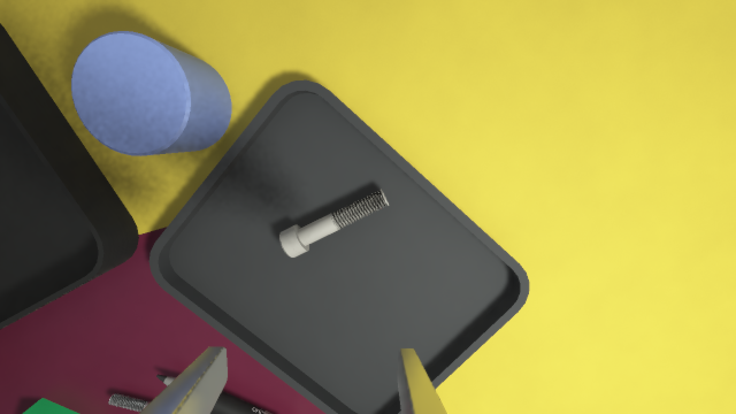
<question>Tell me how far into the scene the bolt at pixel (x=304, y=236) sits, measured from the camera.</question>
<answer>0.22 metres</answer>
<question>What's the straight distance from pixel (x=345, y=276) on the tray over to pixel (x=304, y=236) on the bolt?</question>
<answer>0.044 metres</answer>
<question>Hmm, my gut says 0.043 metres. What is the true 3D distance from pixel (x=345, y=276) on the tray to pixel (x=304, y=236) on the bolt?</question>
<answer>0.044 metres</answer>
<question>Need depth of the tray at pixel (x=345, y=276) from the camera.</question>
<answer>0.241 metres</answer>
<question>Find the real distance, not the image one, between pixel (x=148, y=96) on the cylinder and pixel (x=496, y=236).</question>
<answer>0.216 metres</answer>
